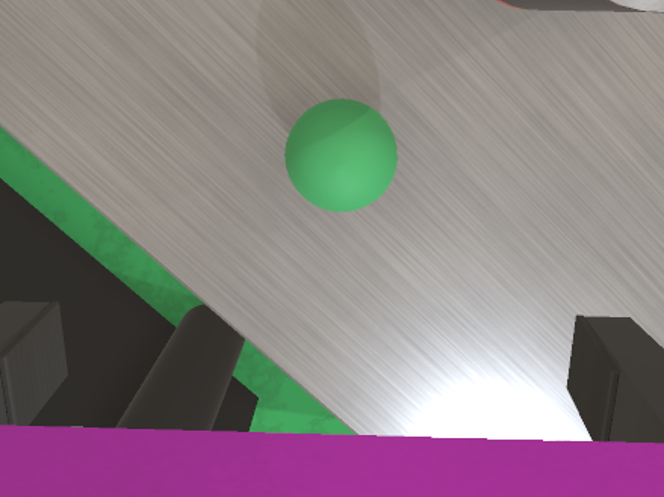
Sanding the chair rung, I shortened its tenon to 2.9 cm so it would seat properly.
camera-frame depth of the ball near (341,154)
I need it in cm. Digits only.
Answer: 24.5
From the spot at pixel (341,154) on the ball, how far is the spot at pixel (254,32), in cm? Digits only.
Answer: 6.5
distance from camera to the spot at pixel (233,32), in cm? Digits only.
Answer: 27.3
